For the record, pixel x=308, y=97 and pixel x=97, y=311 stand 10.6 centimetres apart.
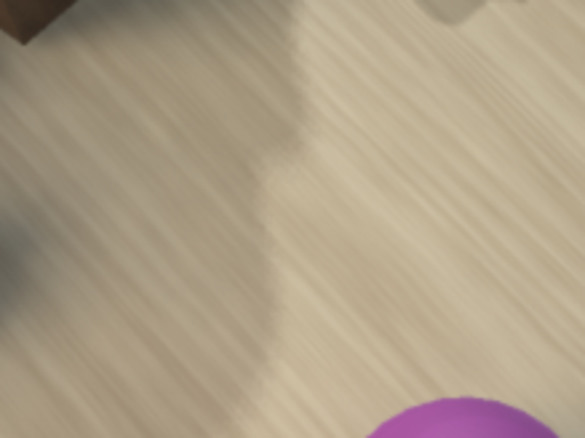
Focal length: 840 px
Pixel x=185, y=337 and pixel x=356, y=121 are 9.9 centimetres apart.
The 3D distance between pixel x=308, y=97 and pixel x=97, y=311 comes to 10.6 centimetres.
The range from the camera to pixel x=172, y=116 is 30.8 centimetres.
